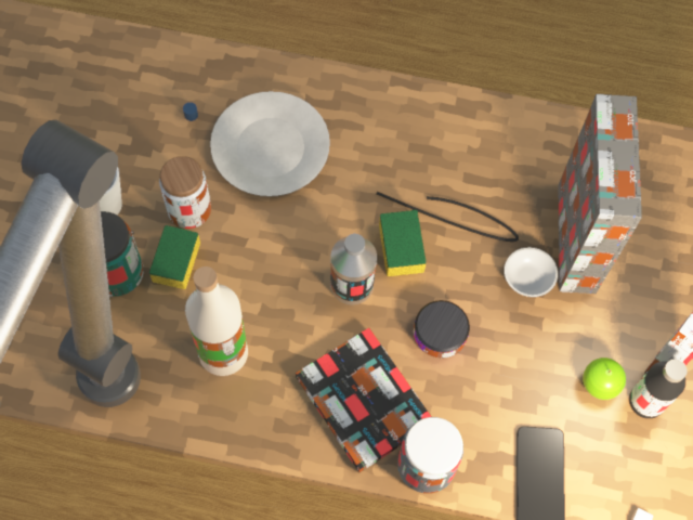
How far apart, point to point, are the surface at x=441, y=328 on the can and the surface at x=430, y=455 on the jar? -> 0.24 meters
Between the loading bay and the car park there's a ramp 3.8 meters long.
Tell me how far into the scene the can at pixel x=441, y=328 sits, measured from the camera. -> 1.73 meters
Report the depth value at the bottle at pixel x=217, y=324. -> 1.55 meters
